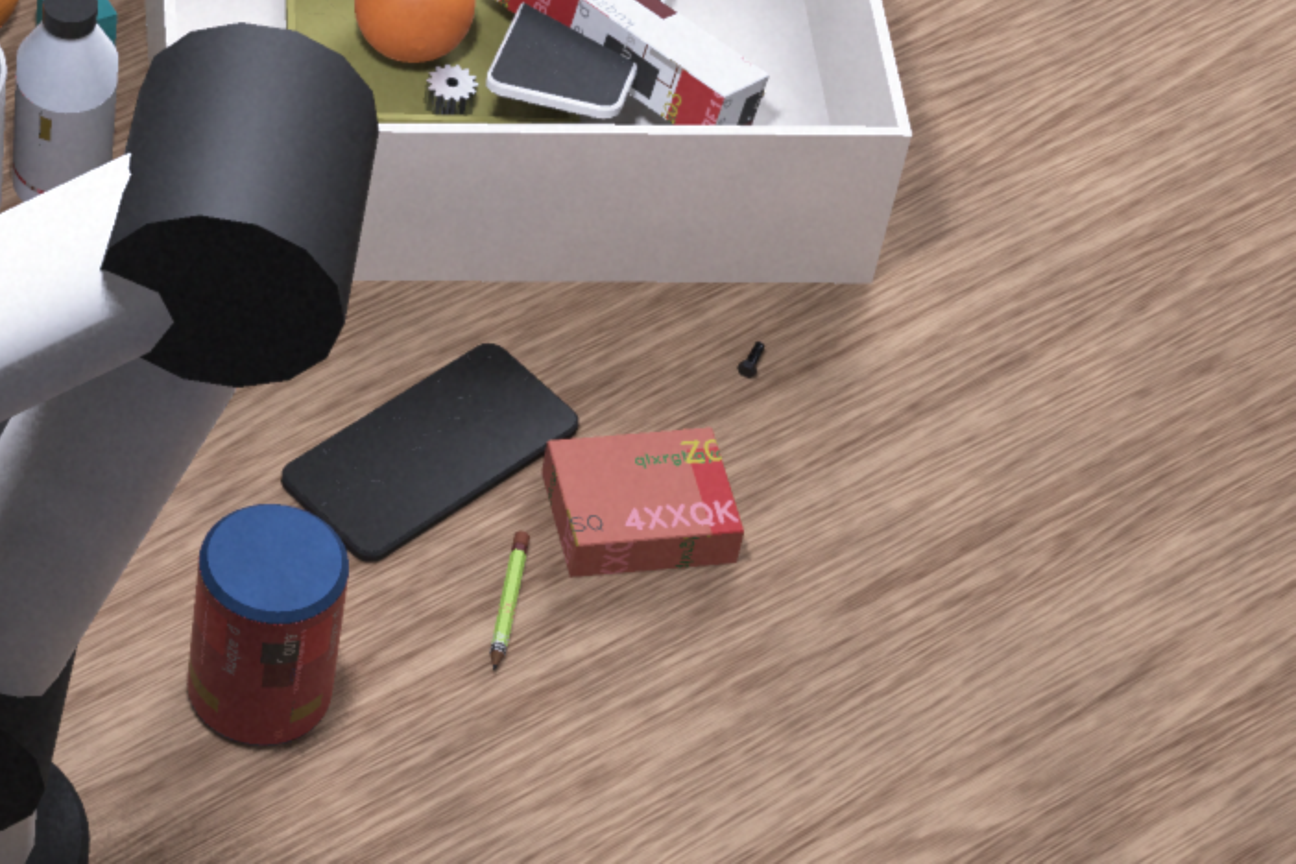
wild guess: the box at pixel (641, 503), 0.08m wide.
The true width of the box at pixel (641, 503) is 0.1m.
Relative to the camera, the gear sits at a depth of 2.36m.
